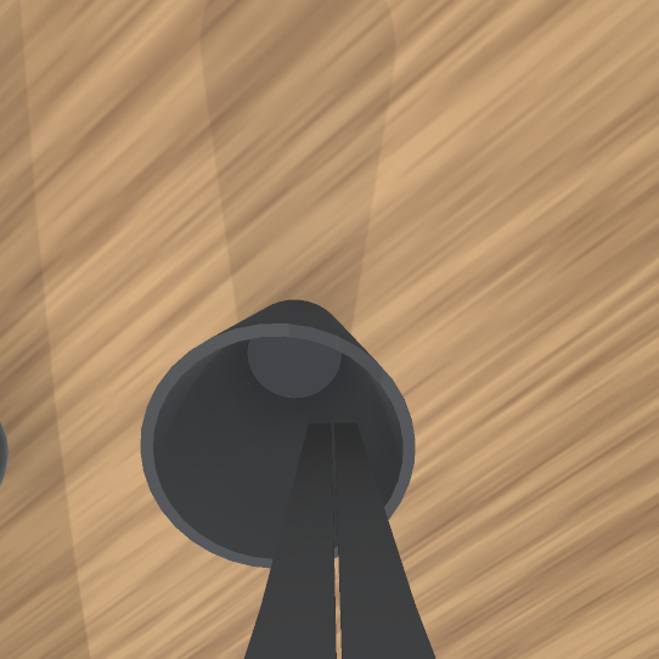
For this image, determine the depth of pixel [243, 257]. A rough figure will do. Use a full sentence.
Along the camera's viewing axis, pixel [243, 257] is 7 inches out.
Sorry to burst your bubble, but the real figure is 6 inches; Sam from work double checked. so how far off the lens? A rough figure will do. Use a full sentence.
Seen from the camera, pixel [243, 257] lies at a depth of 6 inches.
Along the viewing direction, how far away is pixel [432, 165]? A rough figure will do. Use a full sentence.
The camera sees pixel [432, 165] at a depth of 6 inches.
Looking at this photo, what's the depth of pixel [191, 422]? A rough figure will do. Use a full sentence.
The z-distance from the camera to pixel [191, 422] is 4 inches.
